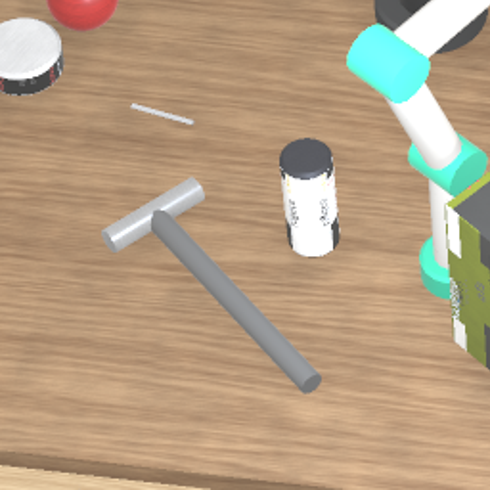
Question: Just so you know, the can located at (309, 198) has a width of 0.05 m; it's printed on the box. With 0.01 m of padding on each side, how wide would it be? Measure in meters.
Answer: 0.07 m

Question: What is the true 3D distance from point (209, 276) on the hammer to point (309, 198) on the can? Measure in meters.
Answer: approximately 0.13 m

